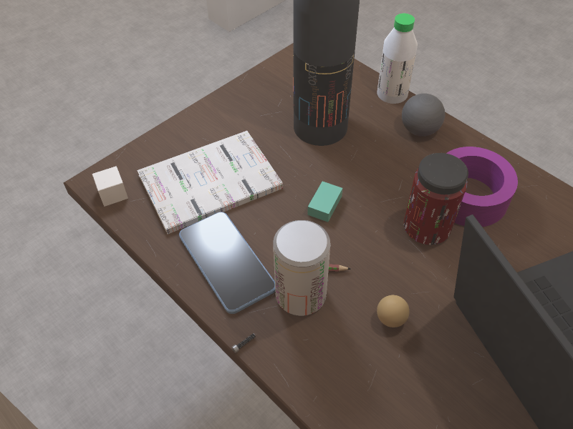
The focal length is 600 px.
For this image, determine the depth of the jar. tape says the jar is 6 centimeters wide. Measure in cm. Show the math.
Physical span ≈ 6.0 cm, as given
Endpoints: (411, 190), (459, 206)
Apparent span = √((459 − 411)² + (206 − 190)²) = 51 px
Distance = focal length × physical span ÷ apparent span = 600 × 6.0 ÷ 51 = 70.6 cm
